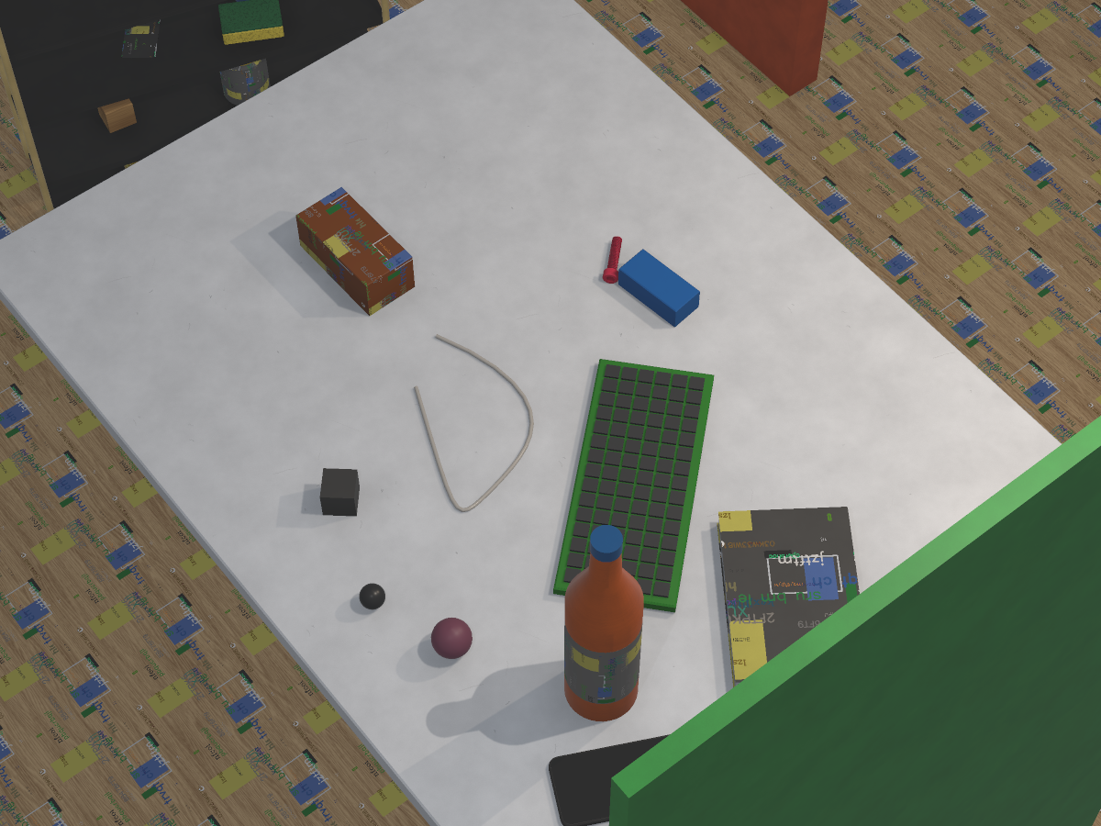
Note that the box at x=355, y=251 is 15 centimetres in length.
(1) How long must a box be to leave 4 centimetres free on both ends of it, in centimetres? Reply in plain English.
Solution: It works out to 23 centimetres.
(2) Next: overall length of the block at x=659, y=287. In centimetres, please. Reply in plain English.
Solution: It's 10 centimetres long.
